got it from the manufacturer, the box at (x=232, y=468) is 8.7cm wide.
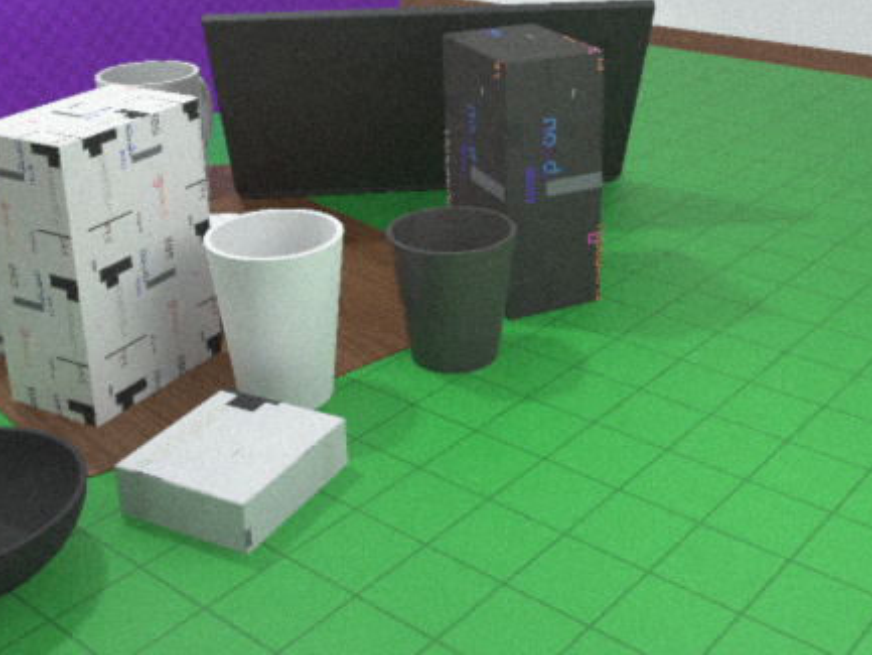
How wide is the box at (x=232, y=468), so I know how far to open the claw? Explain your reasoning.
Real size: about 8.7 cm (from the question)
There's nothing to calculate: the width is 8.7 cm.
